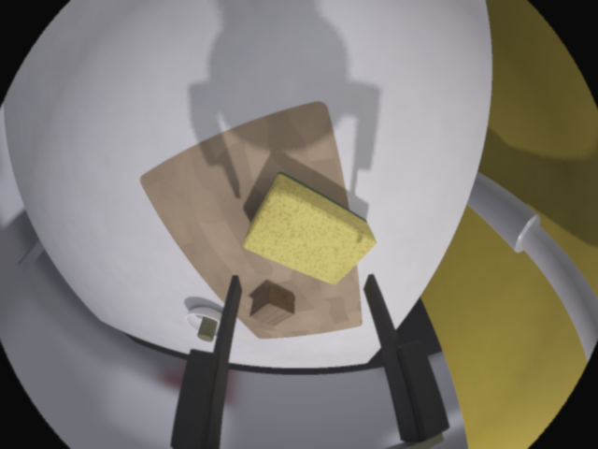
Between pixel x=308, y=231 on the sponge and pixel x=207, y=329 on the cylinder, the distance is 27 centimeters.
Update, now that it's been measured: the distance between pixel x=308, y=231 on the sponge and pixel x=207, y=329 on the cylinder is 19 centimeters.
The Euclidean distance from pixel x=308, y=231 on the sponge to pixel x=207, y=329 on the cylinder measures 19 centimeters.
